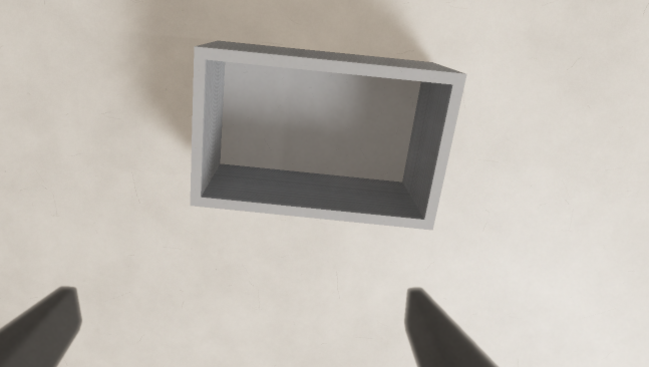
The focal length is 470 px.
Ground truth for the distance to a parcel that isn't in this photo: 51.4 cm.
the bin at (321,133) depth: 33.9 cm
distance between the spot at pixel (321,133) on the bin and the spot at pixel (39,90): 20.6 cm
